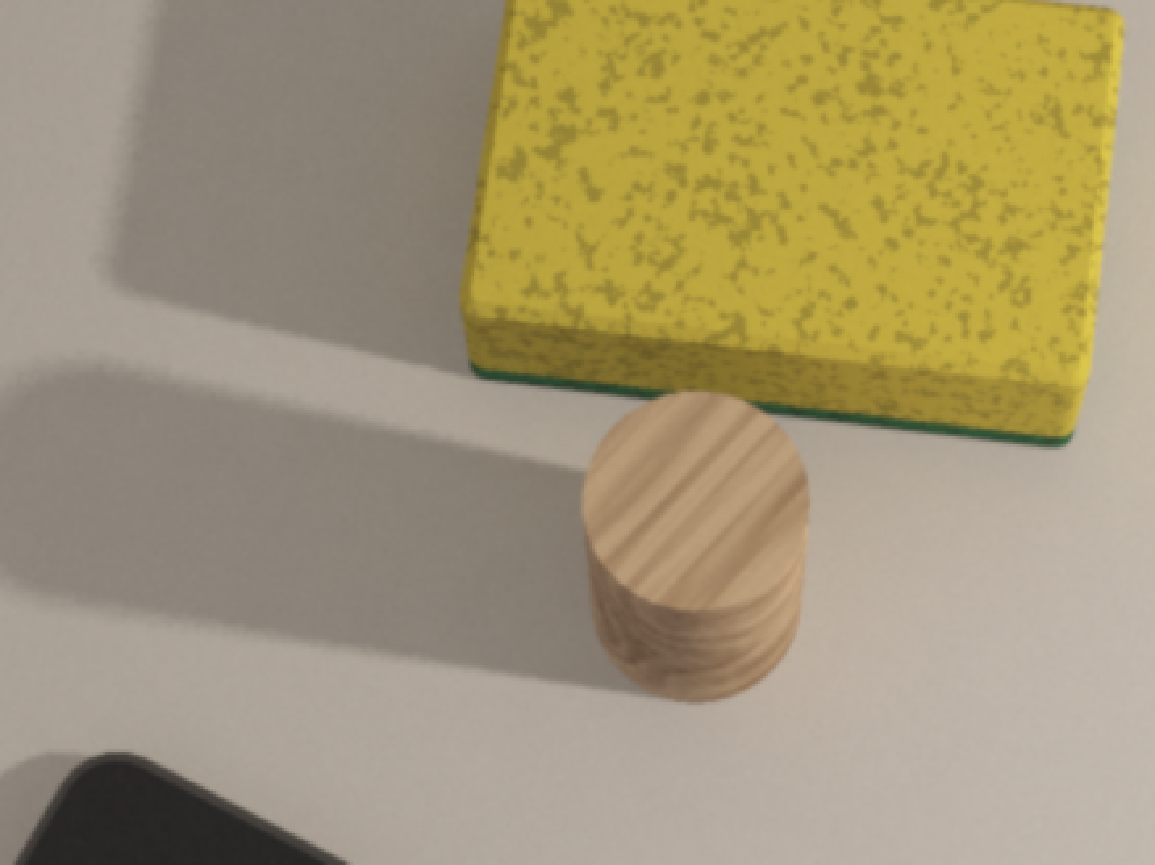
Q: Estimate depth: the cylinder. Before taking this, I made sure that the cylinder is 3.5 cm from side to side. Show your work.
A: Actual size = 3.5 cm (given)
Edges: (588, 548), (806, 548)
Apparent size = 806 - 588 = 218 px
Focal length ≈ 4460 px
Depth = focal length × actual size / apparent size = 4460 × 3.5 / 218 = 71.6 cm
